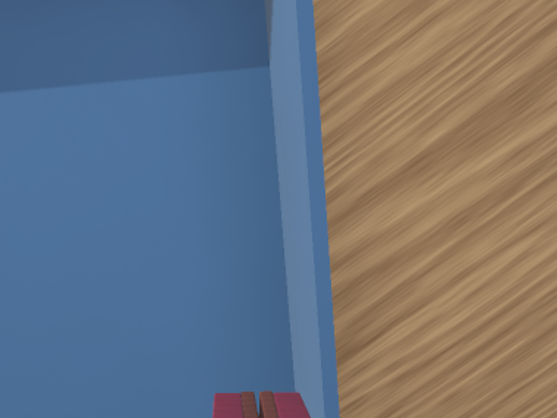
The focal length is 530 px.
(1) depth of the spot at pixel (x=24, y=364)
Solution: about 18.9 centimeters
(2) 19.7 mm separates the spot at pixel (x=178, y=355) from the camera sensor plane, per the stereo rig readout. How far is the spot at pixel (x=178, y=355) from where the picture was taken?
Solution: 19.7 mm can't be right. It looks like about 19.7 centimeters.
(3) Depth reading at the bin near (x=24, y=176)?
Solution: about 17.6 centimeters
